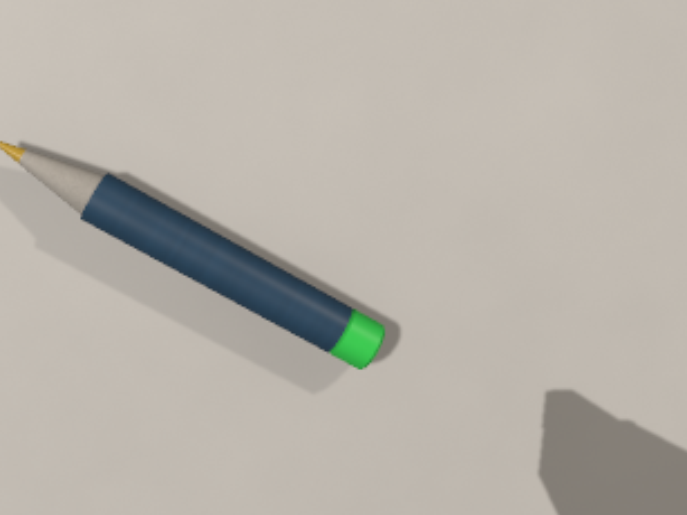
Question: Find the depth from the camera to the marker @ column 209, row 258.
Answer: 9.9 inches

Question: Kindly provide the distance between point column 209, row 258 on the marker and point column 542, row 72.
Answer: 4 inches

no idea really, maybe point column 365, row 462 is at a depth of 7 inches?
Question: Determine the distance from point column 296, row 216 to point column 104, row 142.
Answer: 2.1 inches

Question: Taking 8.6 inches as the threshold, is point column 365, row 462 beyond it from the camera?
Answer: Yes

